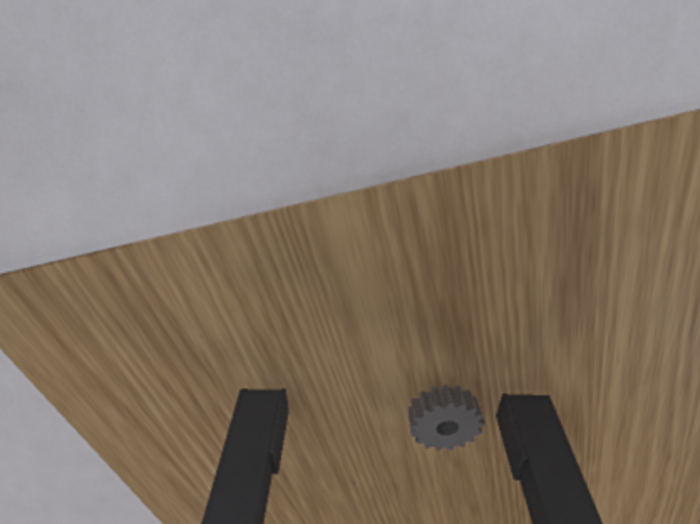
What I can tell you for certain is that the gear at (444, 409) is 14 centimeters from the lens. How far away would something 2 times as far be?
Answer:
28 centimeters
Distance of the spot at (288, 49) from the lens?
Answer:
9.2 centimeters
